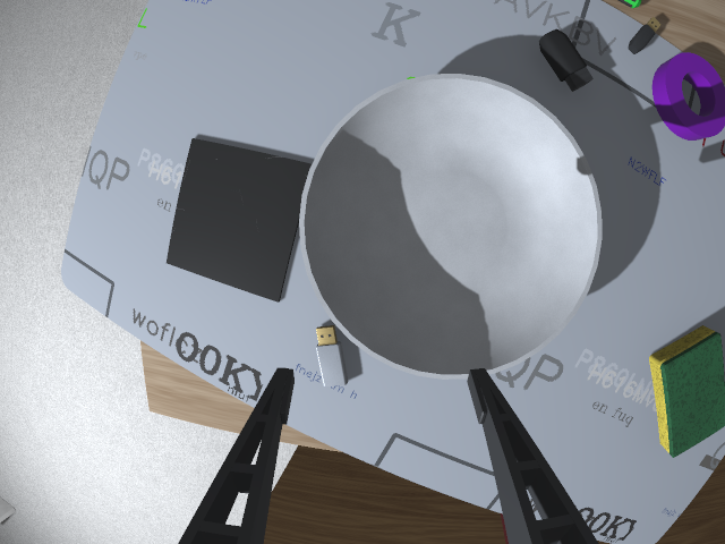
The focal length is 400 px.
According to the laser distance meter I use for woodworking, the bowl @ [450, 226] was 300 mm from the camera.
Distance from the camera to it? 300 mm
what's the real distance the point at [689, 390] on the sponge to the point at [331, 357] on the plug 320 mm
